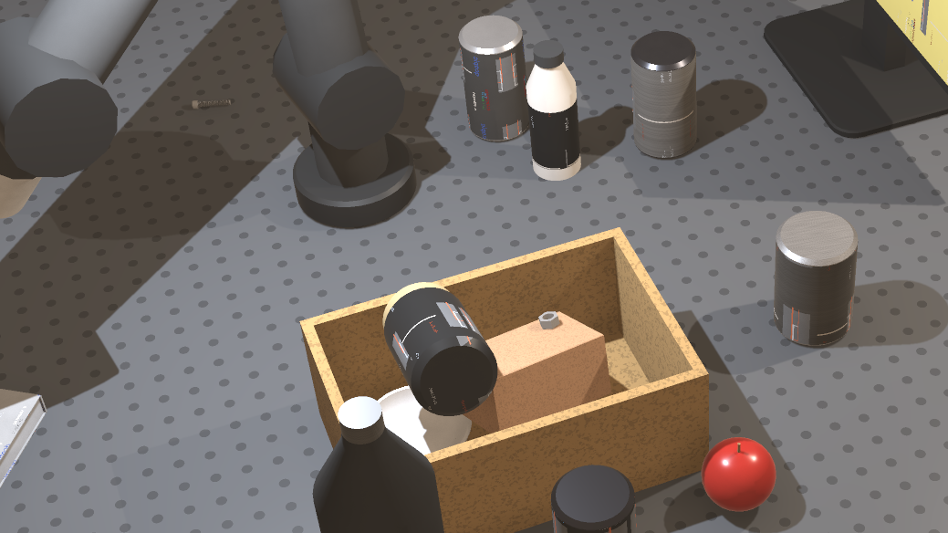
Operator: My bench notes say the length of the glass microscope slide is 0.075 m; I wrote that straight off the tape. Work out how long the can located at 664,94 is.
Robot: 0.13 m
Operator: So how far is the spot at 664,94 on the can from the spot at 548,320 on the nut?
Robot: 0.34 m
